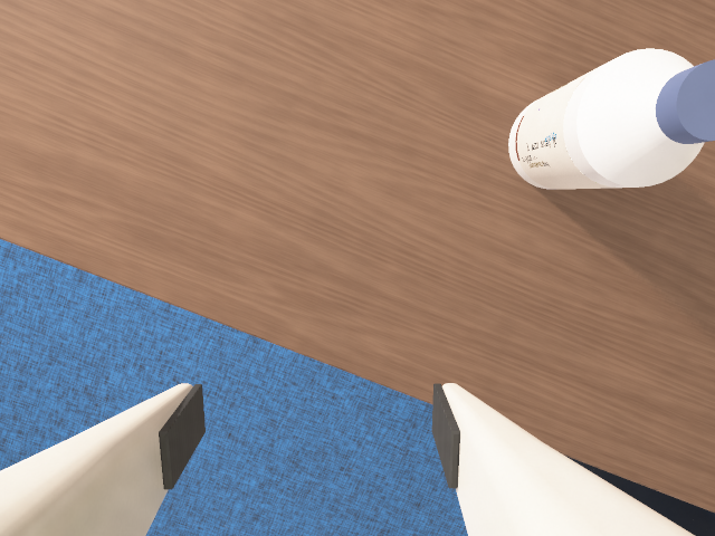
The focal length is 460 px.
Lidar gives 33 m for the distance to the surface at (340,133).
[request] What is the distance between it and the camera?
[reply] About 32.7 cm, going by the photo. Is 33 m a typo?
